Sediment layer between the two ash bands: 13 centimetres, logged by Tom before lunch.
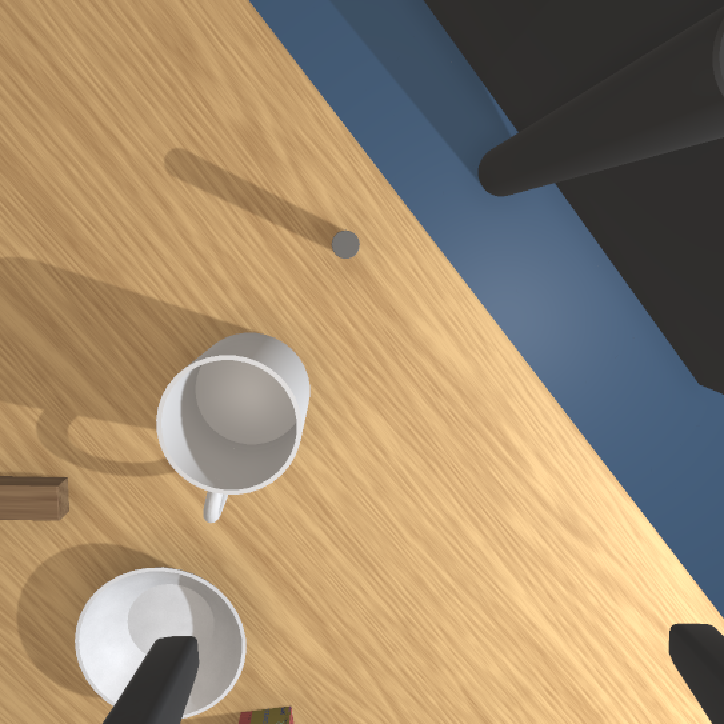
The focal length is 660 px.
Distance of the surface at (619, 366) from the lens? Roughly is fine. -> Roughly 130 centimetres
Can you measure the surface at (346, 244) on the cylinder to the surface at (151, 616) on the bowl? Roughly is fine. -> Roughly 34 centimetres
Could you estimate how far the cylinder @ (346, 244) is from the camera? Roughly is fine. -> Roughly 40 centimetres
